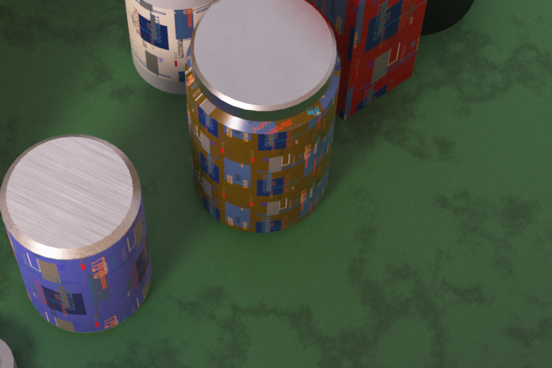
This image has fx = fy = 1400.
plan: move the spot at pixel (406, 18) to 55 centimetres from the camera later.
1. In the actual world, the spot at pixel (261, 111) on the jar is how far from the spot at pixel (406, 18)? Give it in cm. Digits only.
14.8
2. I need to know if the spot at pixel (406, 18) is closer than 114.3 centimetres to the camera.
yes
